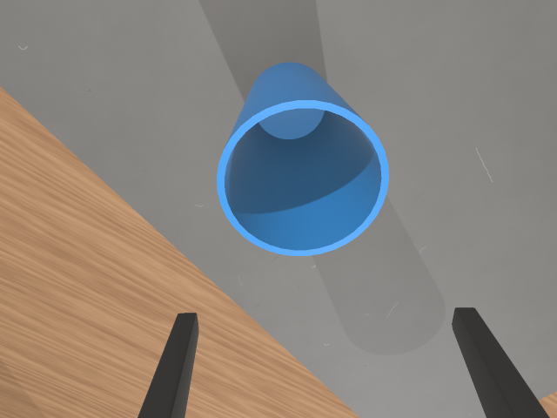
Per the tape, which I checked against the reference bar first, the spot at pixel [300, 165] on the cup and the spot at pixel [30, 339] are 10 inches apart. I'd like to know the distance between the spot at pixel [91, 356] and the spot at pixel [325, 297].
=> About 7.3 inches.
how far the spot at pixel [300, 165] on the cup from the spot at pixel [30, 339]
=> 10 inches.
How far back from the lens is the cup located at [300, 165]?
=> About 10.7 inches.
